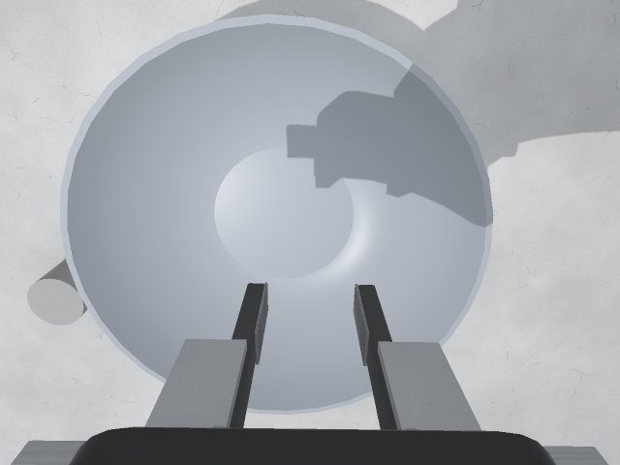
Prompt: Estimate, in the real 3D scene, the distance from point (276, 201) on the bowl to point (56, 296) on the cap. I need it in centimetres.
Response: That's roughly 13cm.

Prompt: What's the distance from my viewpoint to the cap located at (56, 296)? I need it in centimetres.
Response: Roughly 21.3cm from the viewpoint.

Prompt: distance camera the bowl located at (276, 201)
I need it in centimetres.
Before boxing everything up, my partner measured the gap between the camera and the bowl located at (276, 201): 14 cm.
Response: 14cm.

